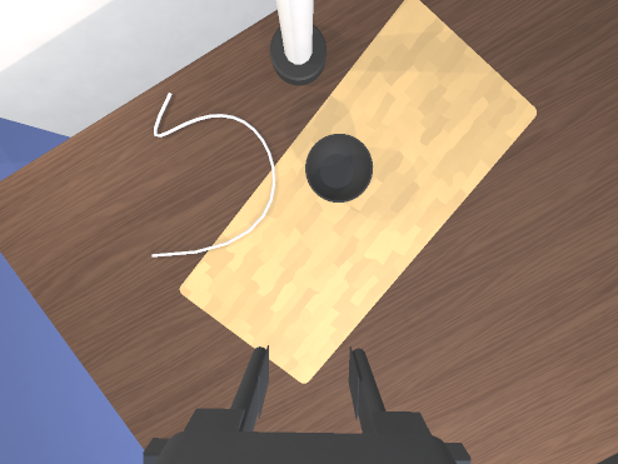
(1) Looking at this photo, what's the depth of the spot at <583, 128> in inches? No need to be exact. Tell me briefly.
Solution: 18 inches, roughly.
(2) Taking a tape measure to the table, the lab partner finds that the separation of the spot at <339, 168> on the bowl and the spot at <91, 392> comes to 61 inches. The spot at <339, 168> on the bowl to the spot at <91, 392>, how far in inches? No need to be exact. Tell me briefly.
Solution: 61 inches
